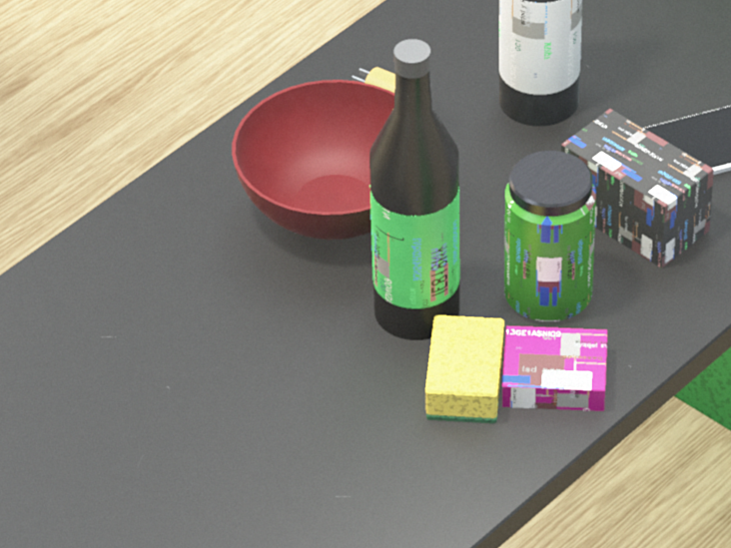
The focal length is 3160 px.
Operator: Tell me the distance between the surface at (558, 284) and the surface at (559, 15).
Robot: 0.28 m.
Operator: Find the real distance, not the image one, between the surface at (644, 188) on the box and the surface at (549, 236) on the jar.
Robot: 0.13 m.
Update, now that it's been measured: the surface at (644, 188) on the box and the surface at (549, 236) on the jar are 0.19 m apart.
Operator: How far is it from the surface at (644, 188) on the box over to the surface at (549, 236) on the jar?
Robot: 0.19 m.
